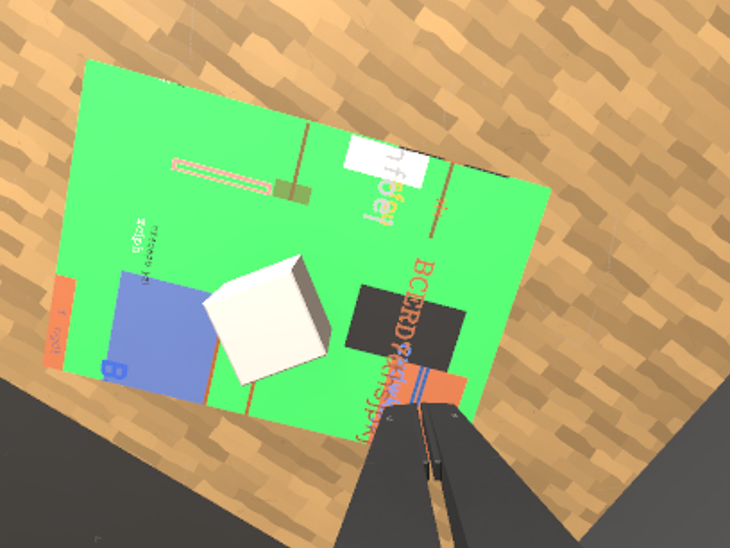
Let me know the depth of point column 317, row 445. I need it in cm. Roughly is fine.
31 centimetres
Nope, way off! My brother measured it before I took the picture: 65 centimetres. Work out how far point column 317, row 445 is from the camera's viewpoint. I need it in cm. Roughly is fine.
65 centimetres
